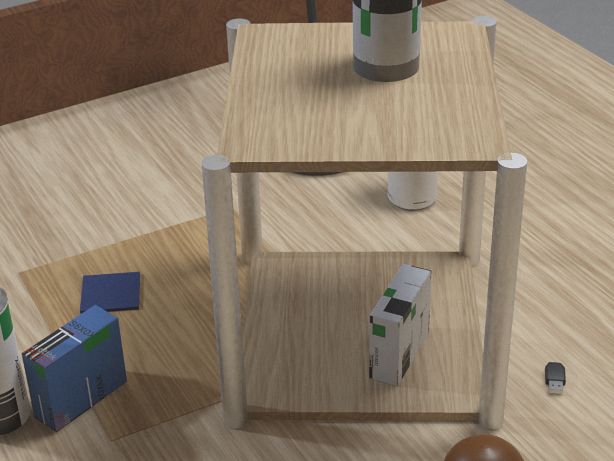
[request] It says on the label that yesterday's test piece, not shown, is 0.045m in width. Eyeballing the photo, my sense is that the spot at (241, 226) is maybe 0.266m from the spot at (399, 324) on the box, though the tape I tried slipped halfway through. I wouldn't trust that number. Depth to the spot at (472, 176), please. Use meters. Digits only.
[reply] 1.193
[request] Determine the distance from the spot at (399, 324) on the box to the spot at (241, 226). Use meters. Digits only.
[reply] 0.247
